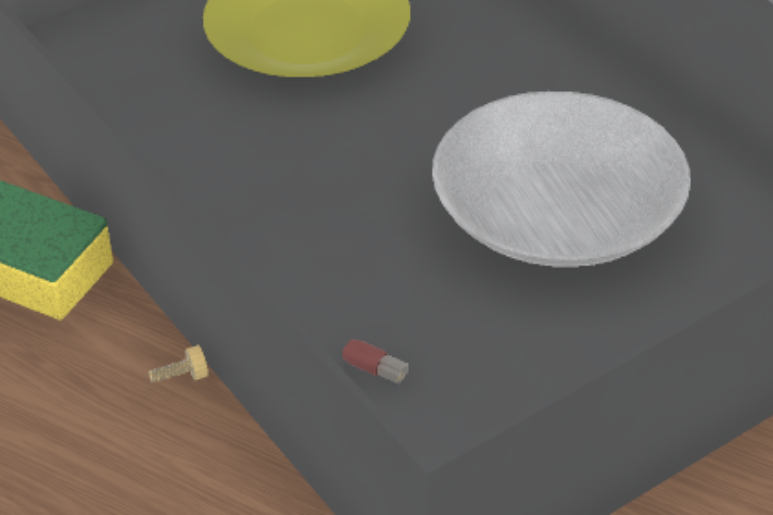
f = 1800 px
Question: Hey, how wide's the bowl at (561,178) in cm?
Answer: 16.2 cm

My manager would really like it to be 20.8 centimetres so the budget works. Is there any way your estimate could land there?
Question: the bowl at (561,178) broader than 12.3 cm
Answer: Yes

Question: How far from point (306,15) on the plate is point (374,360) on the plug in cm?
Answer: 35.9 cm

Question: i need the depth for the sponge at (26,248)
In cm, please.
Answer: 110.5 cm

